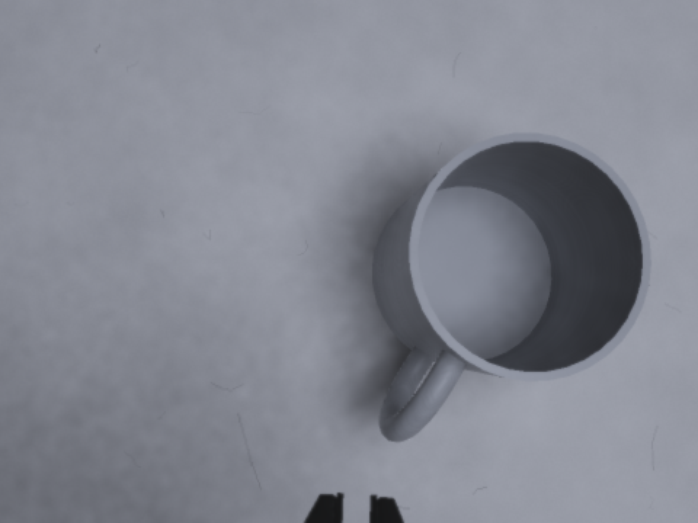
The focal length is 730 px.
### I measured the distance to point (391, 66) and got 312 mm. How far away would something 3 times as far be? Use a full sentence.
Going by the figure you gave, it's 936 mm.

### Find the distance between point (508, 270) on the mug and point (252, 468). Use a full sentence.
Taking depth into account, point (508, 270) on the mug and point (252, 468) are 132 mm apart.

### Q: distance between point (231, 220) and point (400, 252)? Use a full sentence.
In the real scene, point (231, 220) and point (400, 252) are separated by 88 mm, point to point.

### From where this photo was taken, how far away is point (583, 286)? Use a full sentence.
Point (583, 286) is at a depth of 275 mm.

